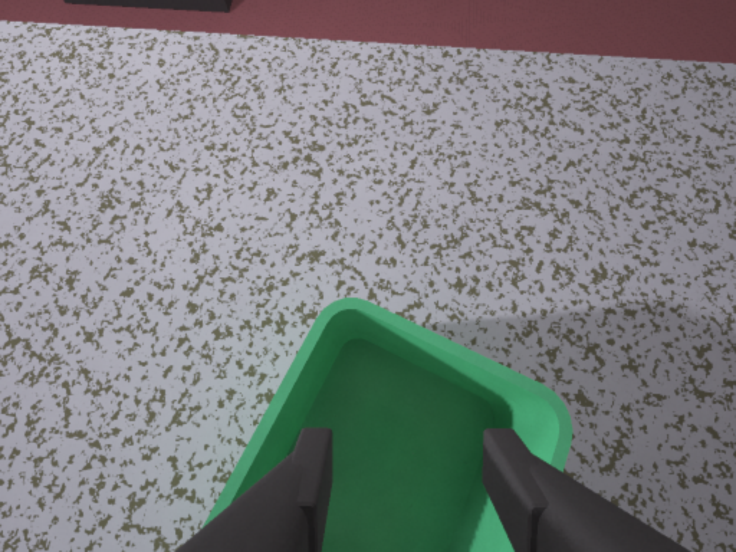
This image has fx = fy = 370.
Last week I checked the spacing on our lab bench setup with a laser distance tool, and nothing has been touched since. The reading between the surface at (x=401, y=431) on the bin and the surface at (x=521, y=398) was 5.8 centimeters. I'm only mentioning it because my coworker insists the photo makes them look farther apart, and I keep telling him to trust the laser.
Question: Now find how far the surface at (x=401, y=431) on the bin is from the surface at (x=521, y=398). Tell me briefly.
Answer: It comes to 5.8 centimeters.

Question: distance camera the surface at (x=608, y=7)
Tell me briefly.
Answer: The camera is 95.1 centimeters from the surface at (x=608, y=7).

